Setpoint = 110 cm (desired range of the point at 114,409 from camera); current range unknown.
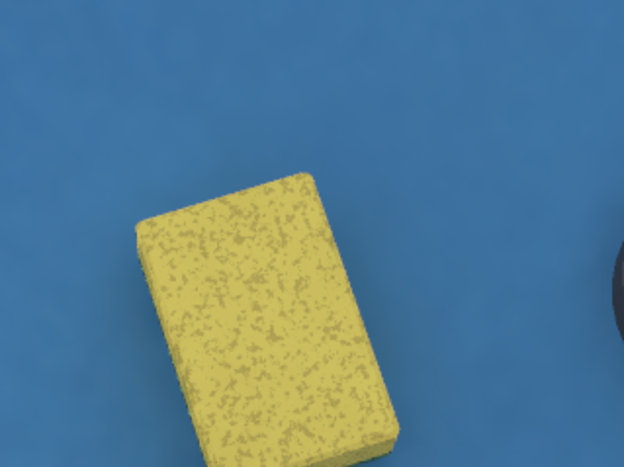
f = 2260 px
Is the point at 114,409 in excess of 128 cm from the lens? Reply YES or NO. NO
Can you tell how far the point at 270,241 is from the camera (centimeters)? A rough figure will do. About 84 cm
